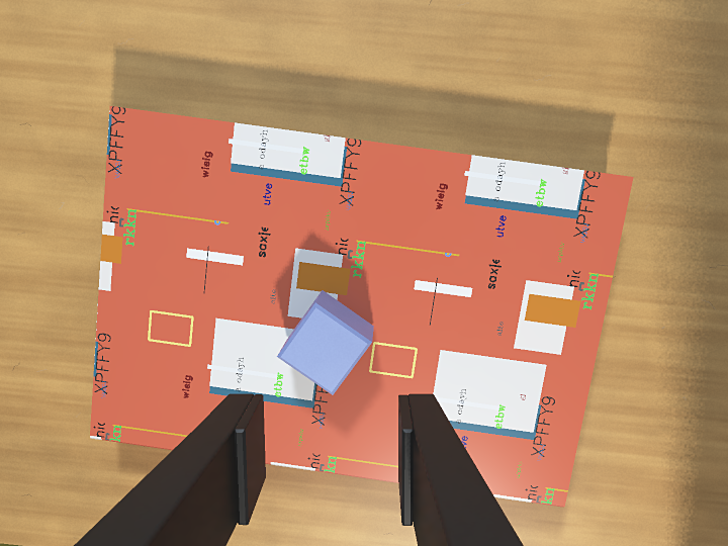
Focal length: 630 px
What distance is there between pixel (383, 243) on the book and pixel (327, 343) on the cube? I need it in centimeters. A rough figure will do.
Roughly 5 cm.

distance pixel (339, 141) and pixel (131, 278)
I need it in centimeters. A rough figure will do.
Around 11 cm, point to point.

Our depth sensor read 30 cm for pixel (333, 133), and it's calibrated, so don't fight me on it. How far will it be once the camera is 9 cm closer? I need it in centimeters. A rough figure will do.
Going by the figure you gave, it's 21 cm.

